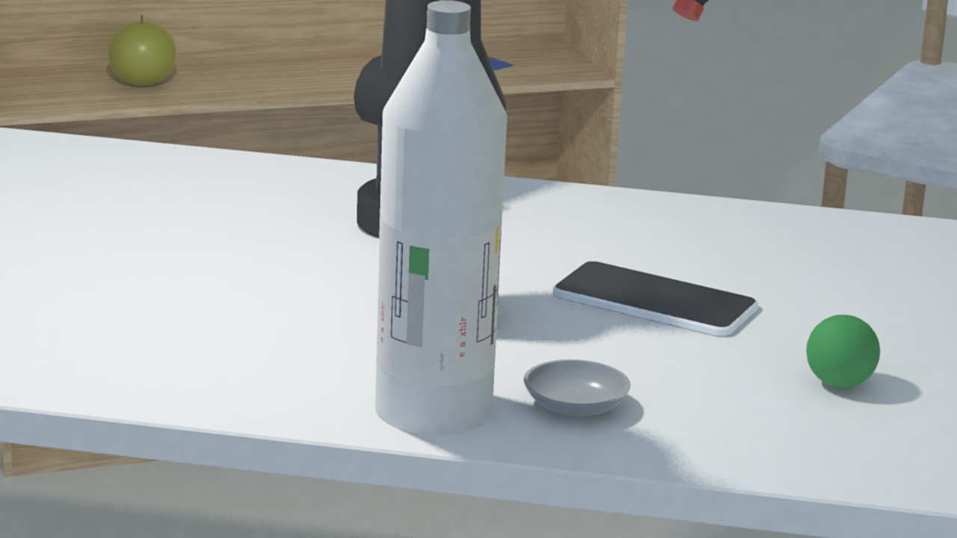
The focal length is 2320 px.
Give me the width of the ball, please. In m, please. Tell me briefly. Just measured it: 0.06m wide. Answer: 0.06m
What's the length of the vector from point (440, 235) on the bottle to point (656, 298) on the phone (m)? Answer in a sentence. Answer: I get 0.37m.
